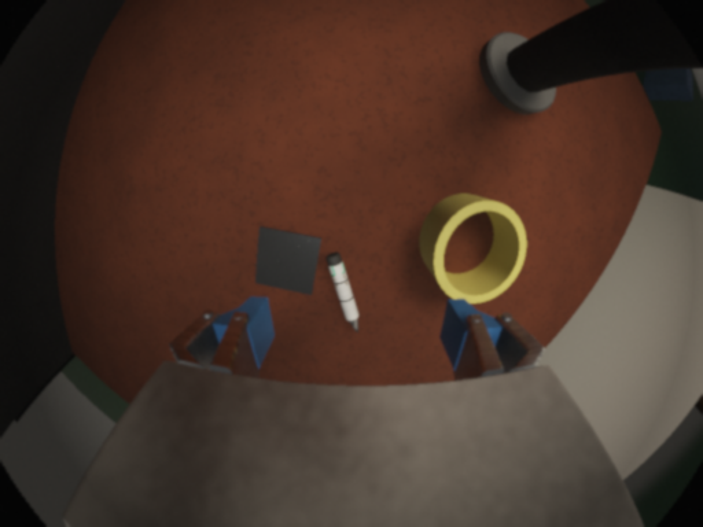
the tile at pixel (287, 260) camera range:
24 cm
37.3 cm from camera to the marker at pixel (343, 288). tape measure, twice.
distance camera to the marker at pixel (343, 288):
37.3 cm
